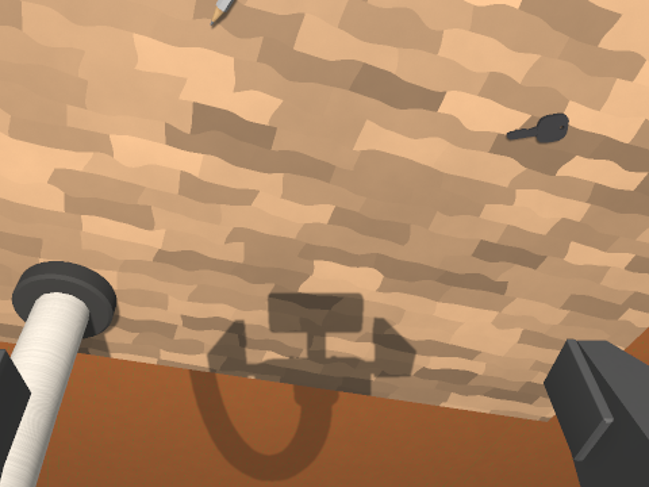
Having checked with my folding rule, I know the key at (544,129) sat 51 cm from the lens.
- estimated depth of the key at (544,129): 51 cm
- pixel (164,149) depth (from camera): 50.3 cm
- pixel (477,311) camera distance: 67.9 cm
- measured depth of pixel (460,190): 55.5 cm
